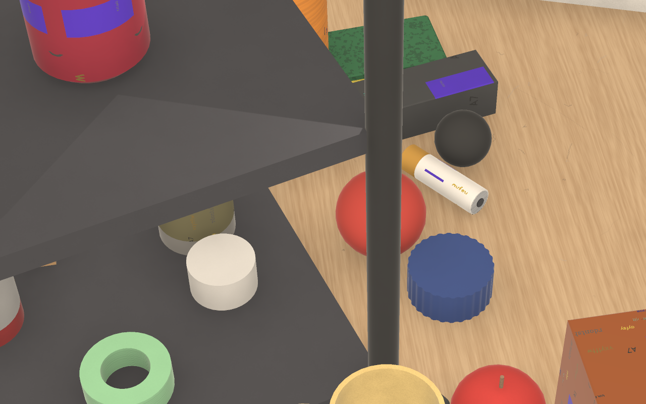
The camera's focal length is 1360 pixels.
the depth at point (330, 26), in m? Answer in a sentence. In camera coordinates, point (330, 26) has a depth of 1.148 meters.
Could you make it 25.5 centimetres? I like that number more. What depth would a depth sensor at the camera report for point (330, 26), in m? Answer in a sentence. The camera depth at point (330, 26) is 1.148 meters.
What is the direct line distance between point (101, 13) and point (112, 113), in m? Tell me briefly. Straight-line distance, point (101, 13) to point (112, 113): 0.055 meters.
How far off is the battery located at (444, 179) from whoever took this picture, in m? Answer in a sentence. The depth of the battery located at (444, 179) is 0.993 meters.
